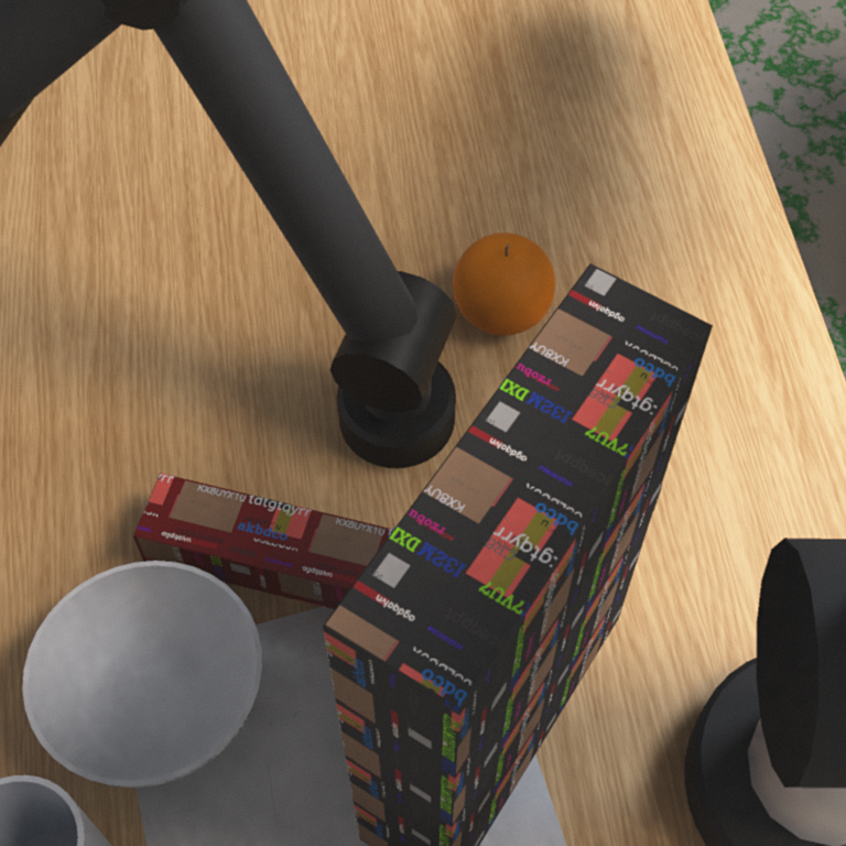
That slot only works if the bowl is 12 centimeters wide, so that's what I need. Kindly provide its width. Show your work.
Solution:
Depth ≈ 74.6 cm
Endpoints: (56, 760), (228, 588)
Size in pixels = sqrt((228 - 56)^2 + (760 - 588)^2) = 243 px
Focal length ≈ 1340 px
Actual size = depth * size in pixels / focal length = 74.6 * 243 / 1340 = 13.5 cm
